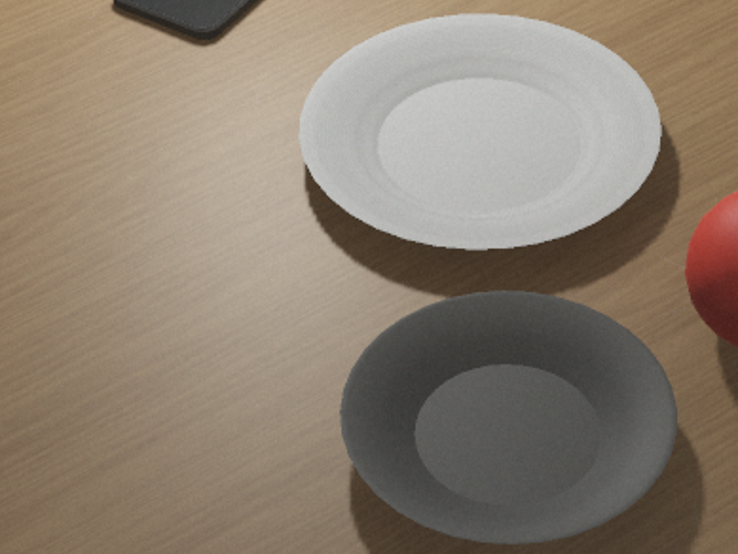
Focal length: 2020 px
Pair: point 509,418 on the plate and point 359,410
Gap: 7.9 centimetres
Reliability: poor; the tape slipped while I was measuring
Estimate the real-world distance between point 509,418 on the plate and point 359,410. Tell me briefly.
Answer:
Around 6.7 centimetres, point to point.
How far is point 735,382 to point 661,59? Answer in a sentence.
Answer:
My estimate is 23.2 centimetres.
